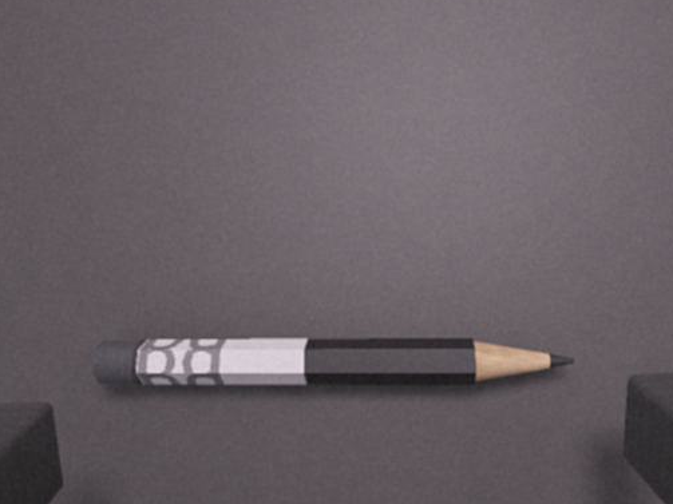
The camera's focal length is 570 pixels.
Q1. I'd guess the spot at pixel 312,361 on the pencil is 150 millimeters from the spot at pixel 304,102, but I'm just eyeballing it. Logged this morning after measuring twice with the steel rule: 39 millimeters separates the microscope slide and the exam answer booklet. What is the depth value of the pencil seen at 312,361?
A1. Approx. 124 millimeters

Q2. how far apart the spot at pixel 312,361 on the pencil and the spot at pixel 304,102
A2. Approx. 66 millimeters

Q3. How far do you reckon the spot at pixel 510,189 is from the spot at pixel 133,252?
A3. Approx. 93 millimeters

